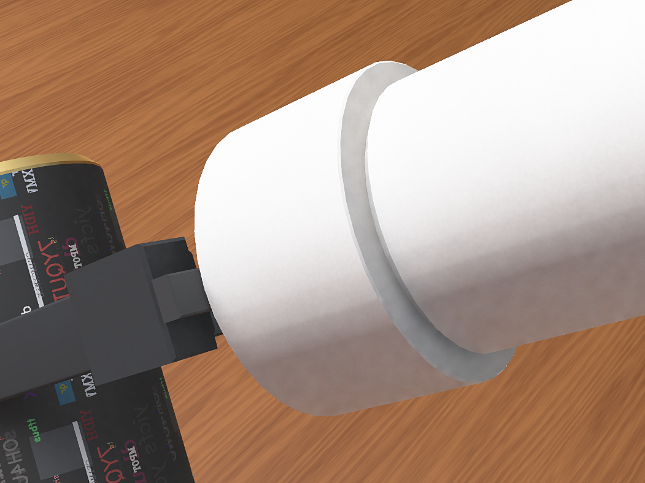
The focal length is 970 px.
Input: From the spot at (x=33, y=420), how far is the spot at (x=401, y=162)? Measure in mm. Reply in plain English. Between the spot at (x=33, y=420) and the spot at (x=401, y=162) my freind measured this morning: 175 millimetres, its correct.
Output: 175 millimetres, going by the figure you gave.
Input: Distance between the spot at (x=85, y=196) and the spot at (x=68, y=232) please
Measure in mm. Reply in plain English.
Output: Straight line: 18 millimetres.
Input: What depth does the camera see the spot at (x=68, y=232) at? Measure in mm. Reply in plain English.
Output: 350 millimetres.
